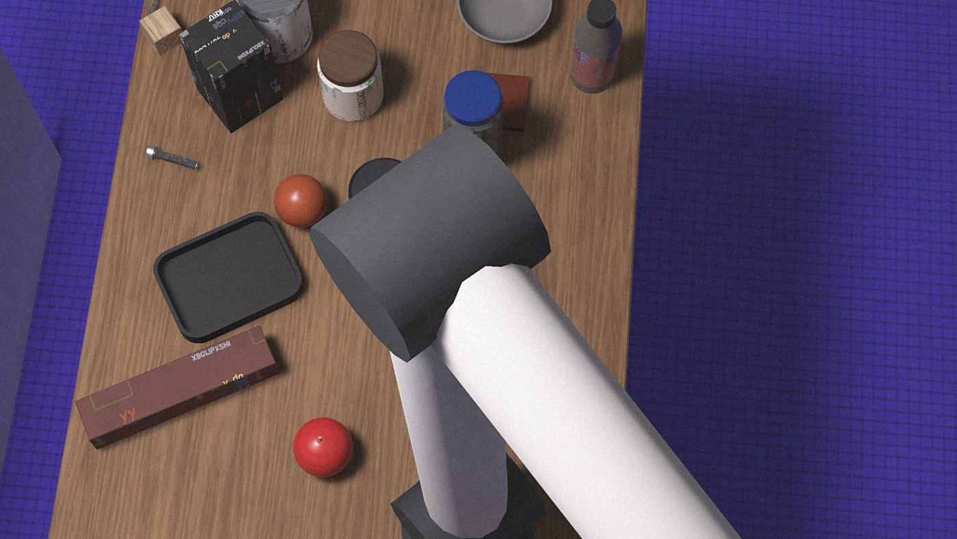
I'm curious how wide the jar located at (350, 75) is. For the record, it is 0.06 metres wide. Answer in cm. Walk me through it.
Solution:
Actual size = 6.0 cm (as stated)
Answer: 6.0 cm
